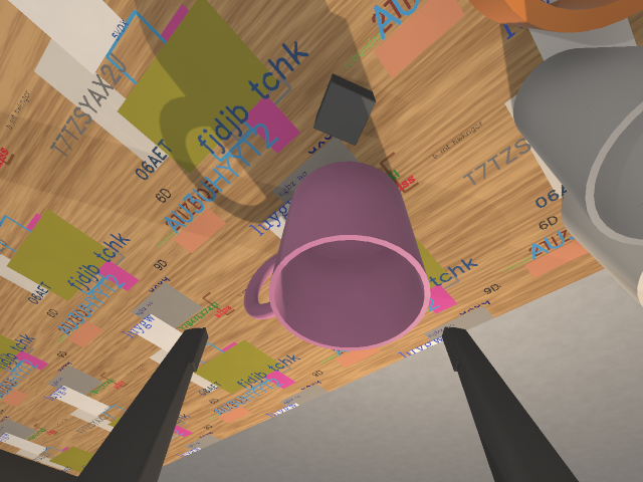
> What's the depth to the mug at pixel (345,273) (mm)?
265
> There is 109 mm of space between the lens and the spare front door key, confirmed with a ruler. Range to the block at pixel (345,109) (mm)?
187
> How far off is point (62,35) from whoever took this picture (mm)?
196
